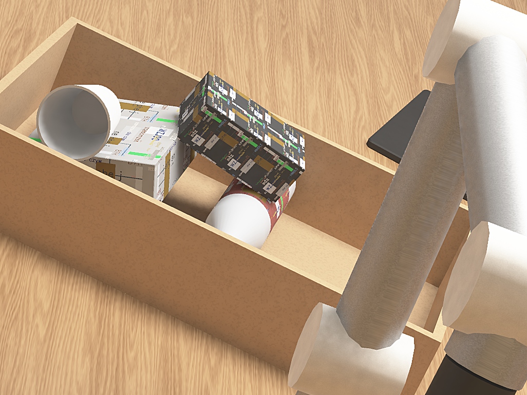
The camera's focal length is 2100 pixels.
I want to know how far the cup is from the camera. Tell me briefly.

2.55 m, roughly.

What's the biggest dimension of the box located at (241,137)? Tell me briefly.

close to 0.17 m

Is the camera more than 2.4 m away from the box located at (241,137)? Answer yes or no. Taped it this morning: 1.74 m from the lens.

No.

